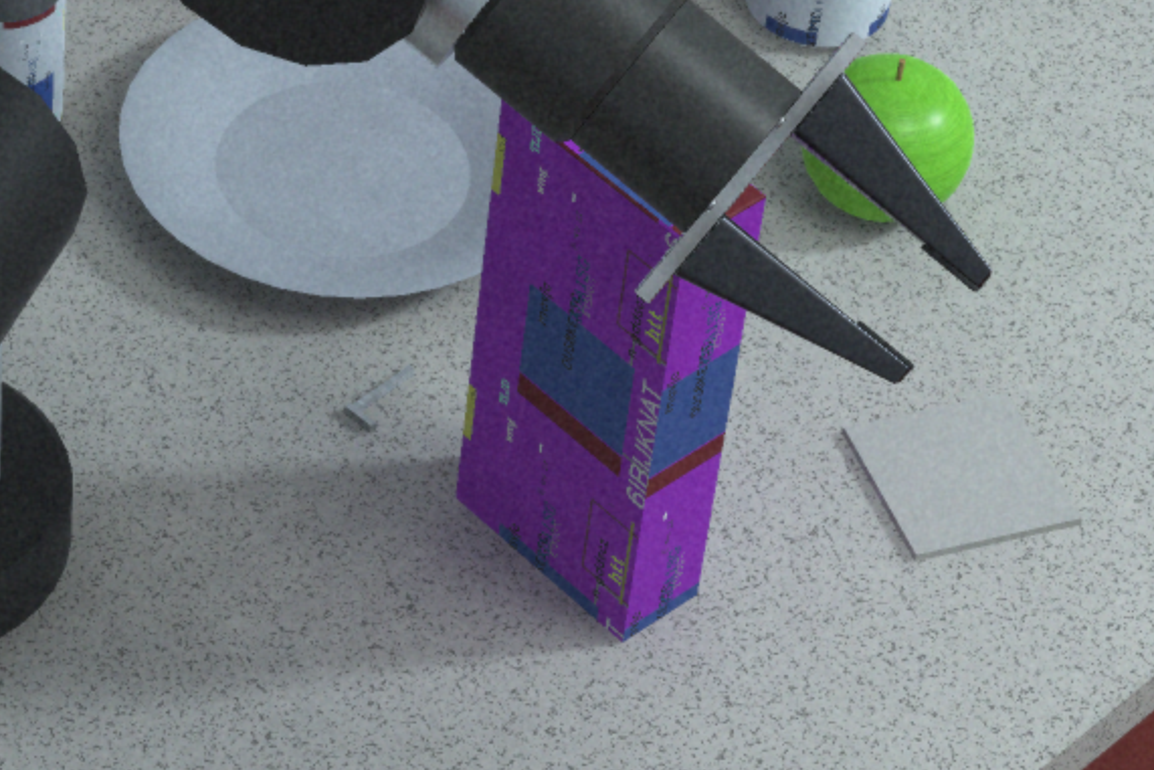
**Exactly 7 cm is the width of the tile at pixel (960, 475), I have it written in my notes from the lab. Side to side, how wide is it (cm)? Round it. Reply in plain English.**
7 cm, as you mentioned.

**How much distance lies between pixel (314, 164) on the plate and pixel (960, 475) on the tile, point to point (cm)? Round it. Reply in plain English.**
Straight line: 30 cm.

